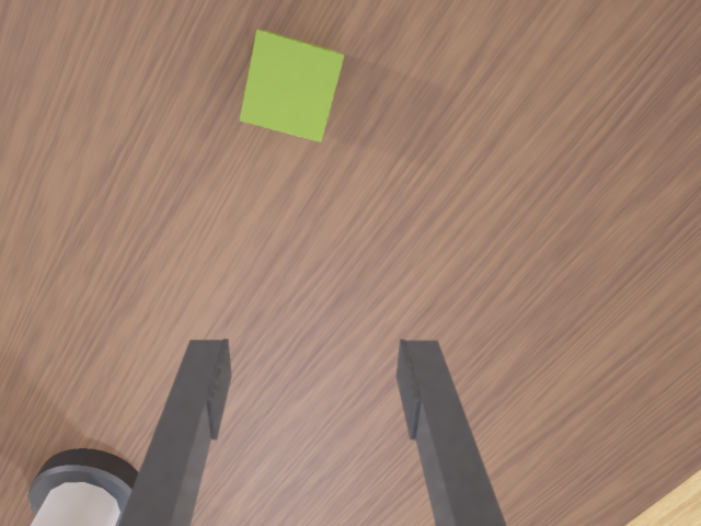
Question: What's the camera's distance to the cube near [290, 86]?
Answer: 236 mm or so.

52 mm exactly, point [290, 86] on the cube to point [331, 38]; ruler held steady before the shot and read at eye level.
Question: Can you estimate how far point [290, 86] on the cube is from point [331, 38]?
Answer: 52 mm, as you mentioned.

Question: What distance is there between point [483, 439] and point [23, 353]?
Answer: 361 mm

